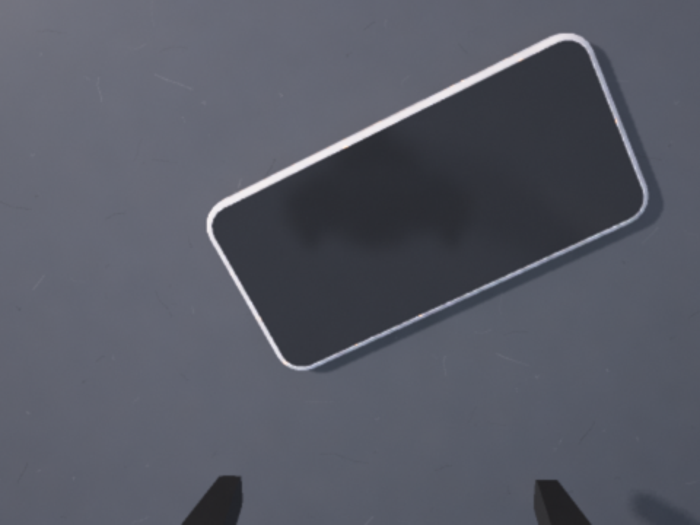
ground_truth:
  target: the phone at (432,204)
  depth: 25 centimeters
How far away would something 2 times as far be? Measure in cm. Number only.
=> 50
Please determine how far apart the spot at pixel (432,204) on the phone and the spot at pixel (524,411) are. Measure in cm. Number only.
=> 9
